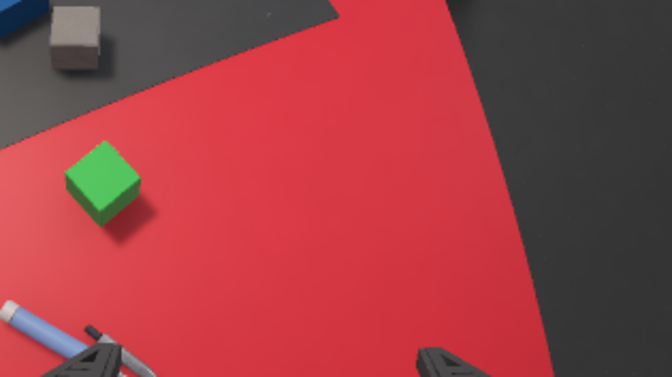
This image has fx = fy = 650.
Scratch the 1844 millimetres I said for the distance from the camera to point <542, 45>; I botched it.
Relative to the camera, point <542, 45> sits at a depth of 1930 millimetres.
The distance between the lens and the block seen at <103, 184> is 358 millimetres.
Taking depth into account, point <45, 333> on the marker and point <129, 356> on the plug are 50 millimetres apart.
